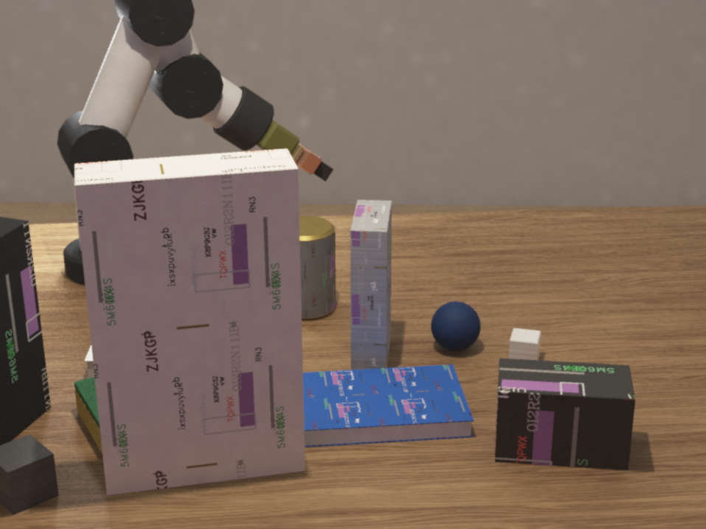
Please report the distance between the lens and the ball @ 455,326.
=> roughly 52.8 inches
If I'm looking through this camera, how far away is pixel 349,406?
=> roughly 48.1 inches
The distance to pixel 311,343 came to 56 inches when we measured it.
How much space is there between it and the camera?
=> 56 inches
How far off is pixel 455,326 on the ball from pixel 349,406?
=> roughly 7.4 inches
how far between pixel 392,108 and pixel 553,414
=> roughly 130 inches
